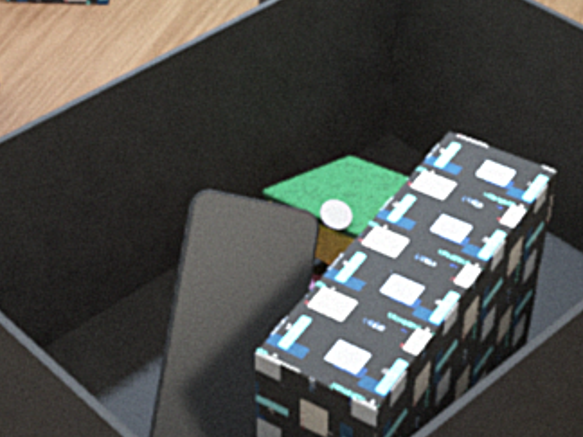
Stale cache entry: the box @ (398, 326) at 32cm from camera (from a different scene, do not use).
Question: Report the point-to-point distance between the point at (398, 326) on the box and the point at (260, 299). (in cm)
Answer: 14cm

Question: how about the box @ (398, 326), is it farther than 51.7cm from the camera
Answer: yes

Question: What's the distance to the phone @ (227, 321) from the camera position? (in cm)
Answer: 74.1cm

